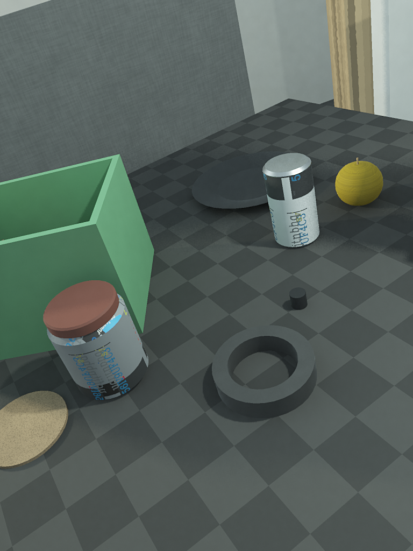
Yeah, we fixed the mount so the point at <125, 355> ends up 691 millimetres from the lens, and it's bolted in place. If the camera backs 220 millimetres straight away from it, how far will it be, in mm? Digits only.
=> 911
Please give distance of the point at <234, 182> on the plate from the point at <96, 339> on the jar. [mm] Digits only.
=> 663
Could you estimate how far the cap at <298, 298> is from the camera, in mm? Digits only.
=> 766
